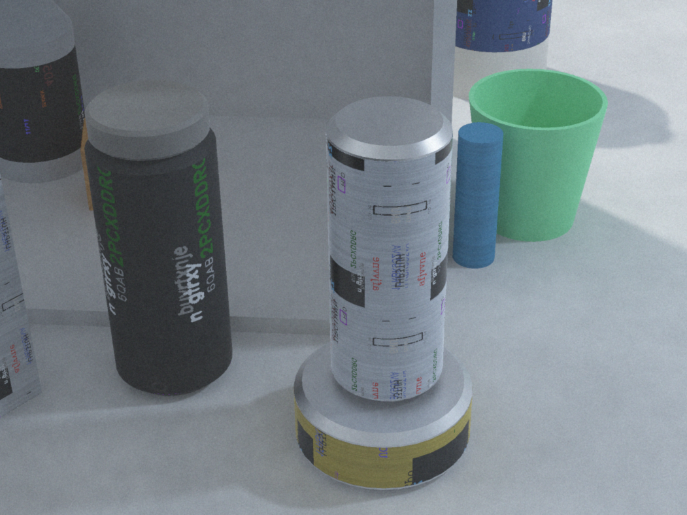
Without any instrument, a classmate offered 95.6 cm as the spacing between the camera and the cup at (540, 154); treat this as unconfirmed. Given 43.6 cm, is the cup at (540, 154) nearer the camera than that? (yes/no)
no
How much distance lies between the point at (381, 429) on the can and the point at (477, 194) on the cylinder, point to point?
19 cm
